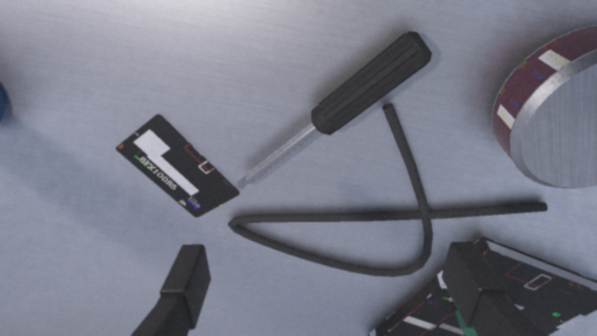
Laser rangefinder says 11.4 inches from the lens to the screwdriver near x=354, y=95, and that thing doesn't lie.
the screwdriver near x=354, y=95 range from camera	11.4 inches.
